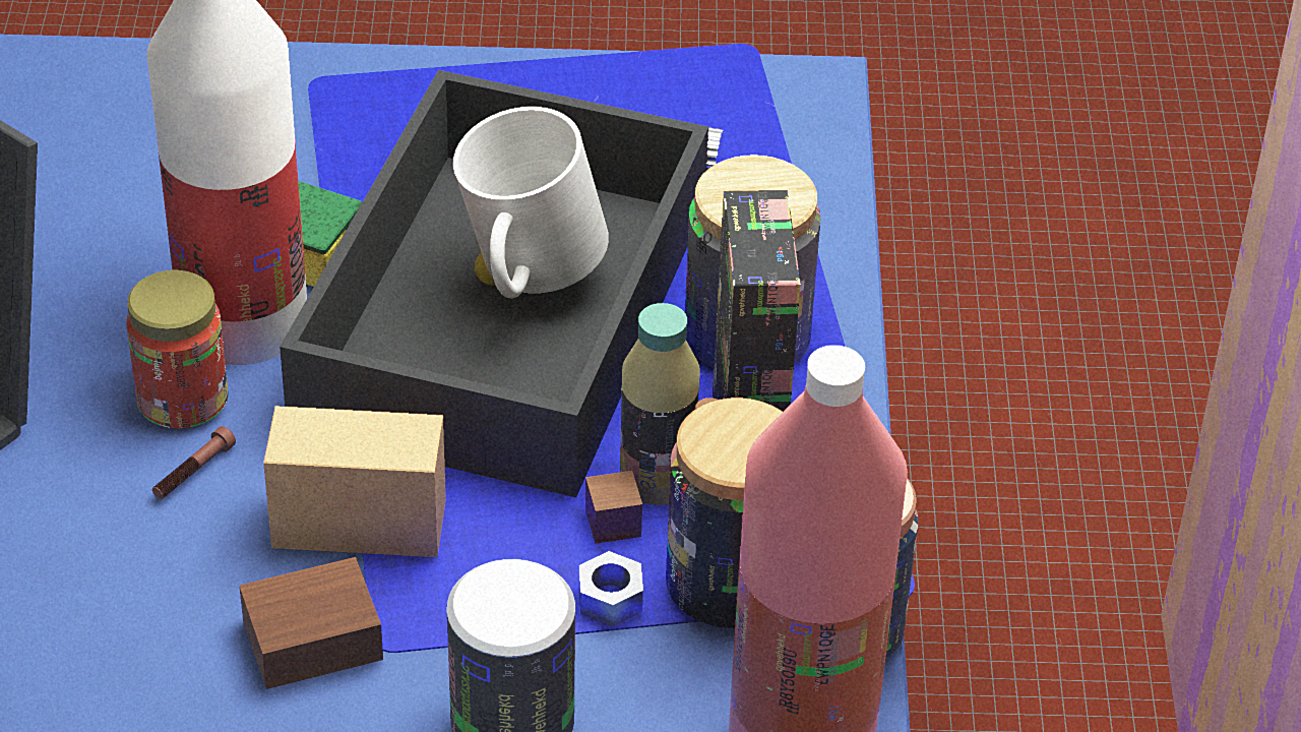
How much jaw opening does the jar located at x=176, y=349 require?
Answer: 0.06 m.
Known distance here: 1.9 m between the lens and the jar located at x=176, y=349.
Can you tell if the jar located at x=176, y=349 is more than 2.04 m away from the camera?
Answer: No.
